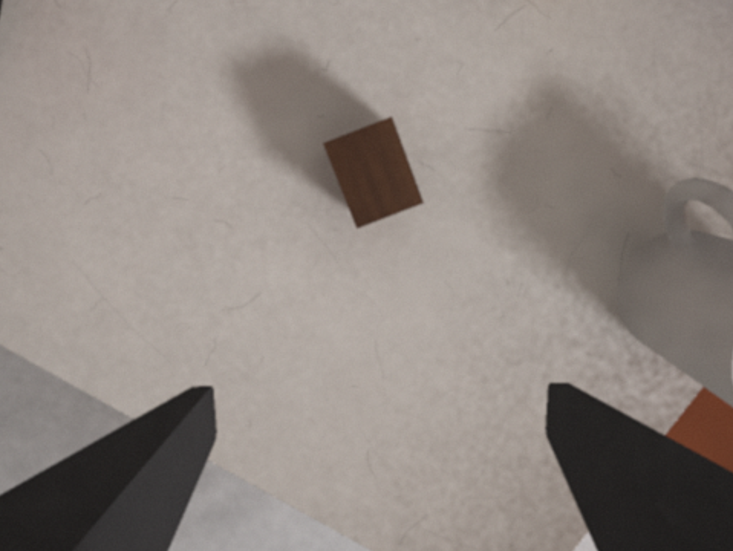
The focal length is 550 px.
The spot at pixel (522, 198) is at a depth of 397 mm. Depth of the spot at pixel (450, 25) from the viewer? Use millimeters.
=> 368 mm
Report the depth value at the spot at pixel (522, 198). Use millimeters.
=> 397 mm
